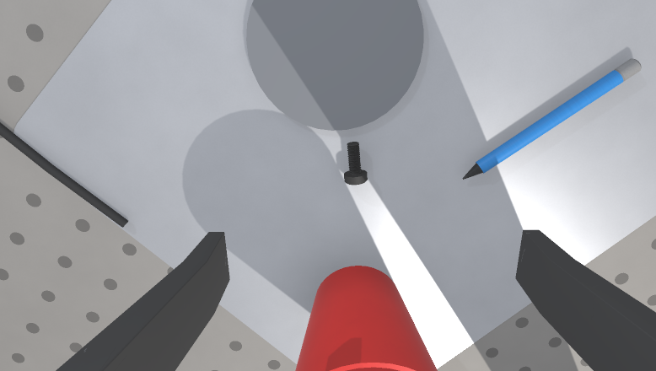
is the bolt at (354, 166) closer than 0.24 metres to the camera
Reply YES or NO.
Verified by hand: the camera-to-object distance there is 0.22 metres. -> YES.
